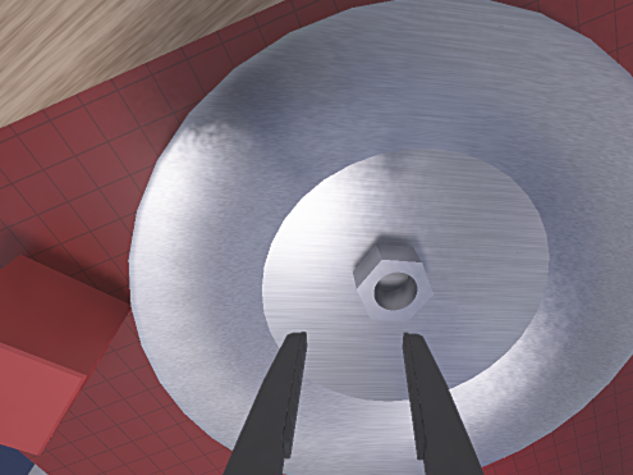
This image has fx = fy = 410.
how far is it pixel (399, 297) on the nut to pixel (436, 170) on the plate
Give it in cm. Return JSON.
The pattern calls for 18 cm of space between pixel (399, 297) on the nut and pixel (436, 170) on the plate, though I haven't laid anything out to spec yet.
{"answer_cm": 6.3}
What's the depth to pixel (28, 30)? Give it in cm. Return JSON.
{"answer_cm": 16.3}
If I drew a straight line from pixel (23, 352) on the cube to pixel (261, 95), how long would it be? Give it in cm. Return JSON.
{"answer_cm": 12.8}
